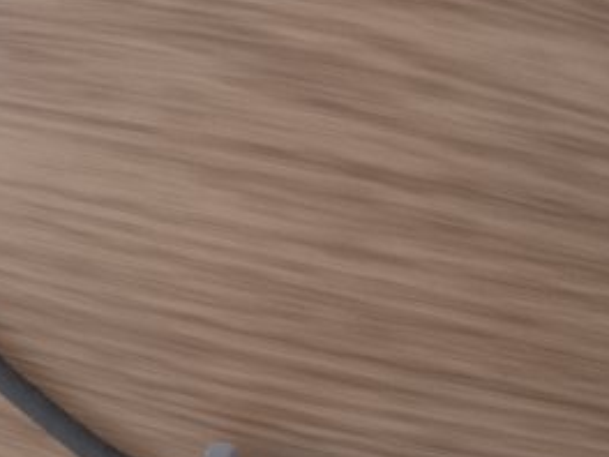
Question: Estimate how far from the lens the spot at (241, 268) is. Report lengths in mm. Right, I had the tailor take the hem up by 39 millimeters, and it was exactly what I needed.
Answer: 129 millimeters.

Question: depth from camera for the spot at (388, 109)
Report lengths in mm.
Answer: 120 millimeters.

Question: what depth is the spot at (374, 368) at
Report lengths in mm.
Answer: 129 millimeters.

